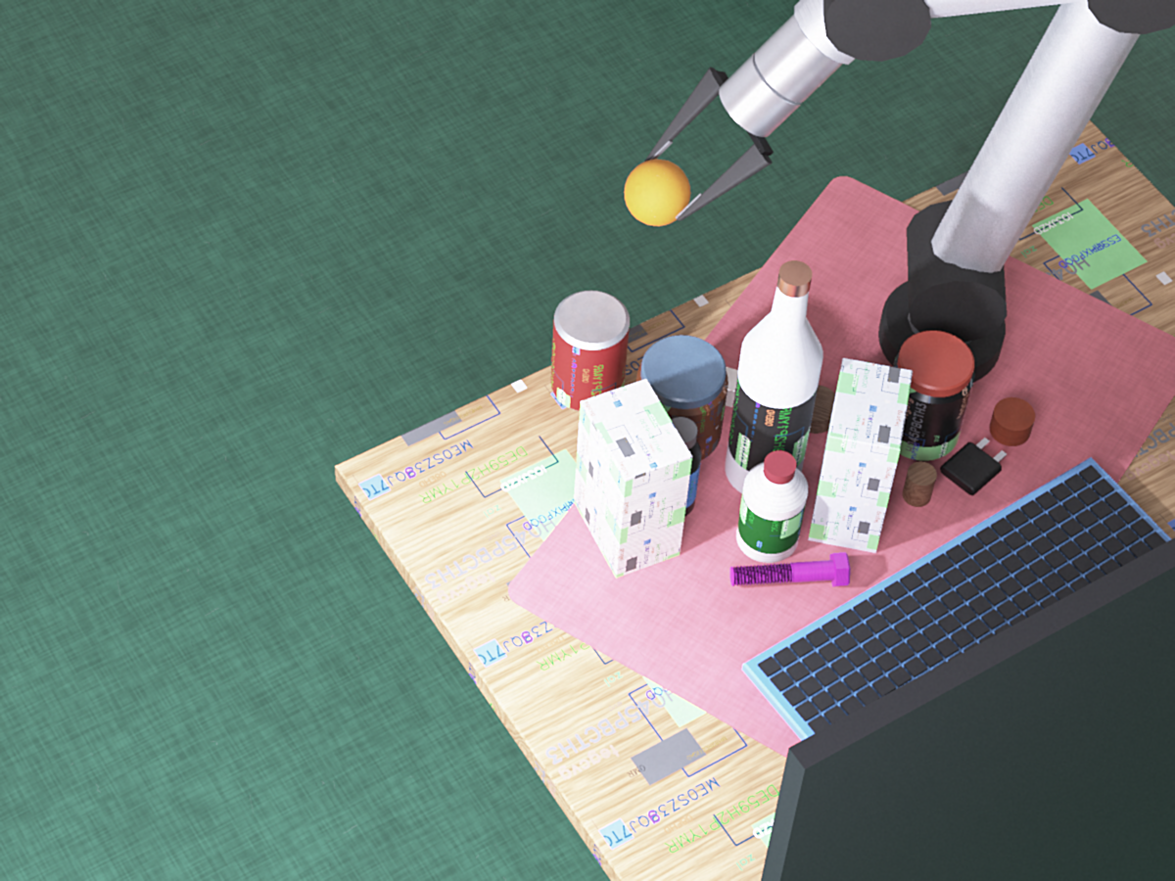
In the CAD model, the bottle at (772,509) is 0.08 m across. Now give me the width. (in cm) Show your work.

Actual span ≈ 8.0 cm (given)
There's nothing to calculate: the width is 8.0 cm.
